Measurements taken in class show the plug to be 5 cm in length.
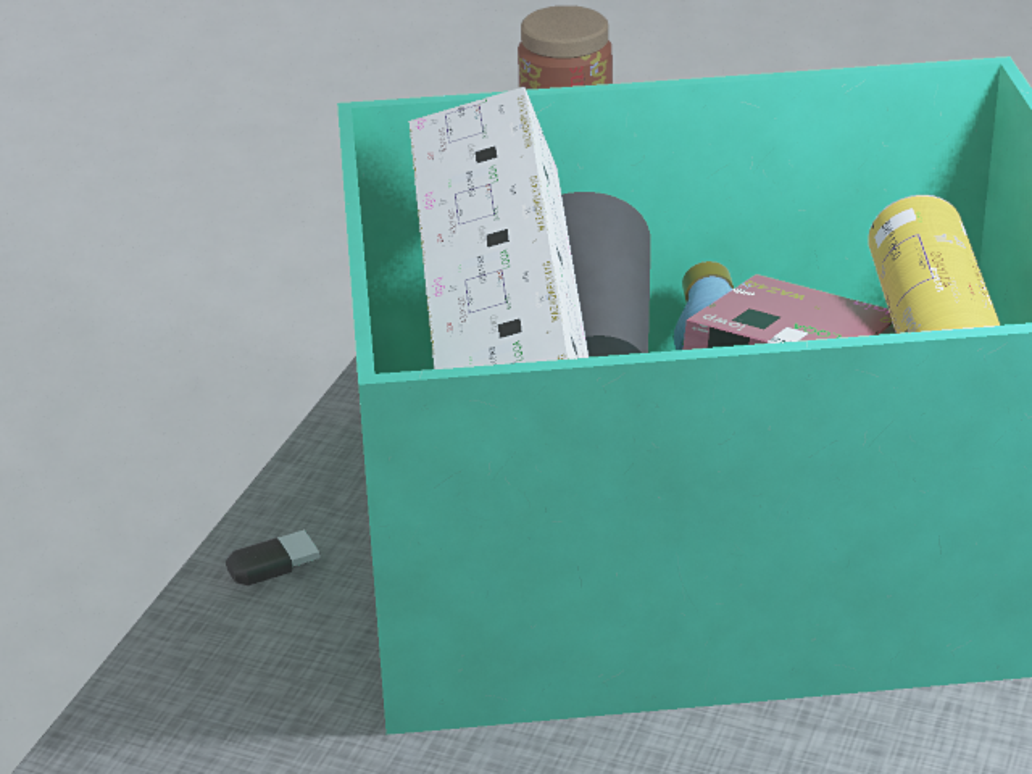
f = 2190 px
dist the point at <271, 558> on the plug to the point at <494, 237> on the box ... 24 cm.
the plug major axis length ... 5 cm.
